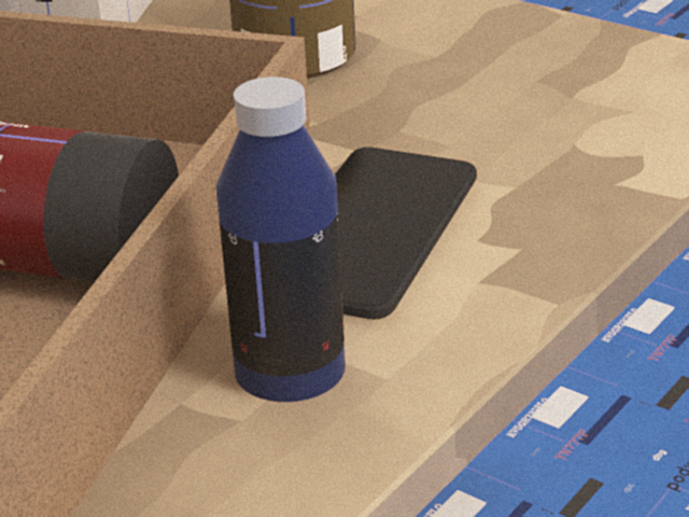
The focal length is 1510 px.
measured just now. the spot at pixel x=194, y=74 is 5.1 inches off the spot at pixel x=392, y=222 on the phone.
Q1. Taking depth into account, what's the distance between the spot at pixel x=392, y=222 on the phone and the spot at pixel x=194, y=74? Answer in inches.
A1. 5.1 inches

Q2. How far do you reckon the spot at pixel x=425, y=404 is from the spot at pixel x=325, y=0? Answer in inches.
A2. approximately 11.3 inches

